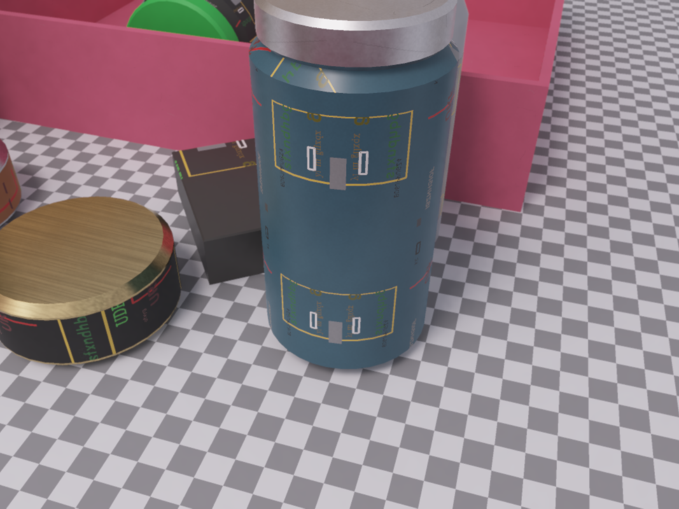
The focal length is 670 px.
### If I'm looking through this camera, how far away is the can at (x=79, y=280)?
It's about 27.3 cm away.

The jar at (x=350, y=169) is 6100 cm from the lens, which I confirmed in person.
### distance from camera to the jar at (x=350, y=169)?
I think there's been a mix-up: it looks like 21.7 cm, not 6100 cm.

